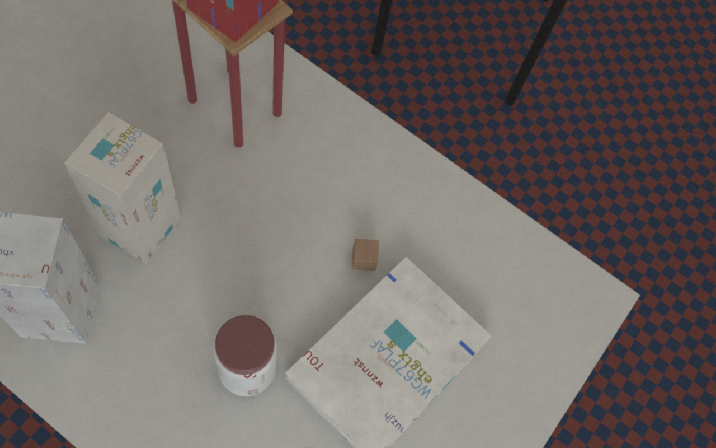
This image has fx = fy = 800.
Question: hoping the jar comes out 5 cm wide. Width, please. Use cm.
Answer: 6.3 cm

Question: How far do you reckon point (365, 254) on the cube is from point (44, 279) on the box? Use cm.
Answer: 37.8 cm

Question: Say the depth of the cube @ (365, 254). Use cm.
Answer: 98.2 cm

